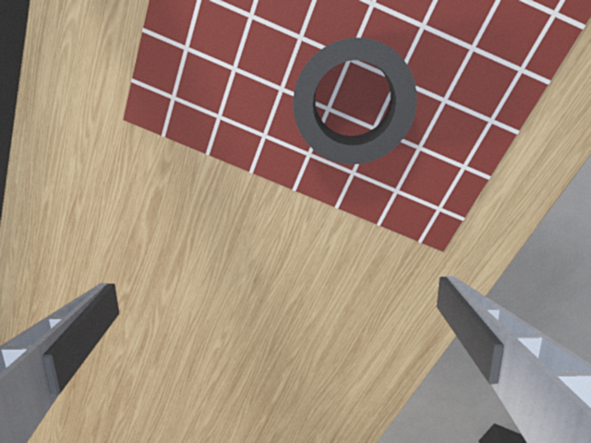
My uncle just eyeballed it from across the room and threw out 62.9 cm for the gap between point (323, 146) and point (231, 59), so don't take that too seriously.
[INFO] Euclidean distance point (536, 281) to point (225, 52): 141.8 cm
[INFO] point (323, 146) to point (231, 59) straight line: 13.3 cm
